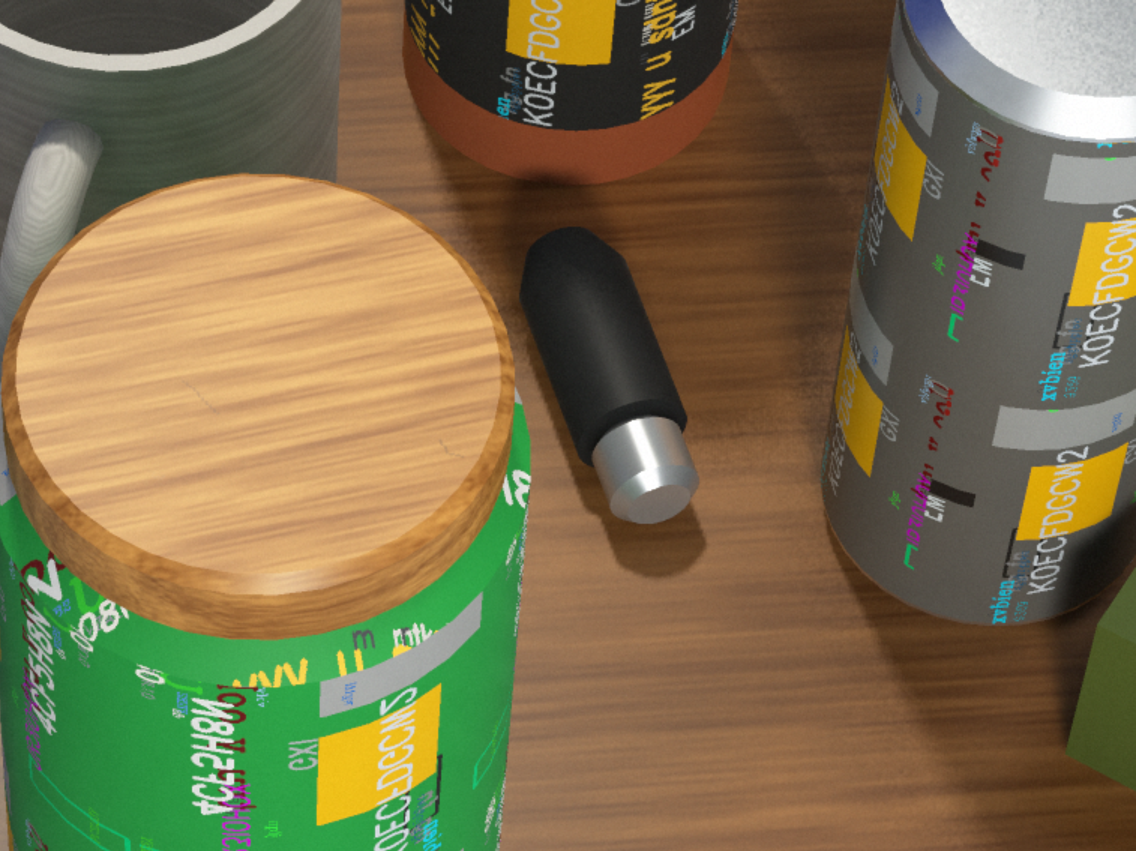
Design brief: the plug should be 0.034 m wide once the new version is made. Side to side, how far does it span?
0.018 m
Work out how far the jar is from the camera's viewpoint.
0.723 m
